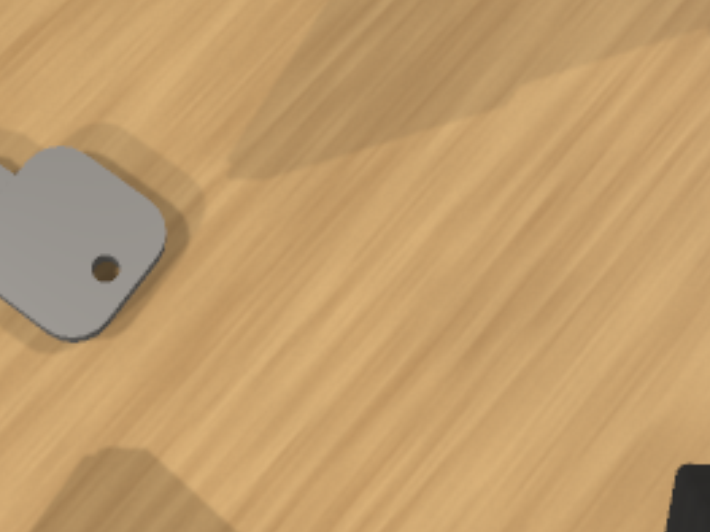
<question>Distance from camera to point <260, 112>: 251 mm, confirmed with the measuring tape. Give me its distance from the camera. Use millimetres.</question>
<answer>251 mm</answer>
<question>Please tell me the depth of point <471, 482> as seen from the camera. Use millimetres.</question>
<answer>238 mm</answer>
